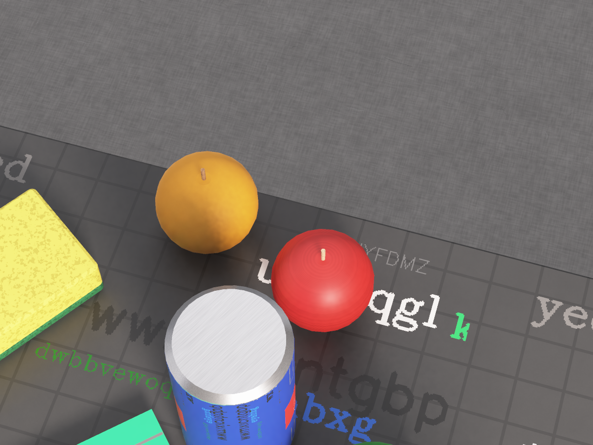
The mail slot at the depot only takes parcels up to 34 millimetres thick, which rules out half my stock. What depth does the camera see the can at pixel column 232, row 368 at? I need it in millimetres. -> Approximately 691 millimetres.
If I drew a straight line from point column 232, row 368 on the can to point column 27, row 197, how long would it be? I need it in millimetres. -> Approximately 222 millimetres.
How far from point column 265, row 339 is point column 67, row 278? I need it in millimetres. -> Approximately 172 millimetres.
